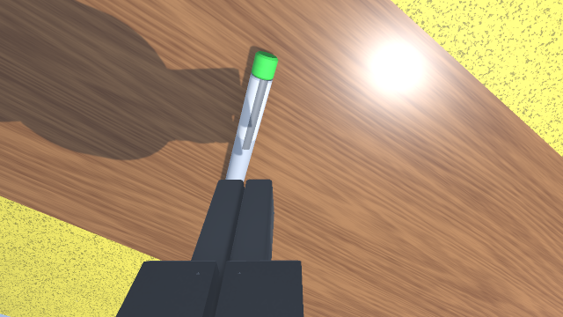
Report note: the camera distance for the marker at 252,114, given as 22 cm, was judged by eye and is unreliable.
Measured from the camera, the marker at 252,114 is 15 cm away.
